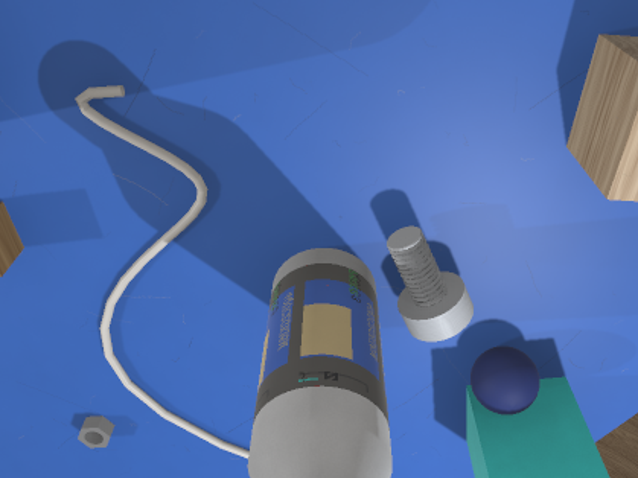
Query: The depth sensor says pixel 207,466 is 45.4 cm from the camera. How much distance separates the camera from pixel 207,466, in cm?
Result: 45.4 cm
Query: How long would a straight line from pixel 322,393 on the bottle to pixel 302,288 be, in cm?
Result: 7.6 cm
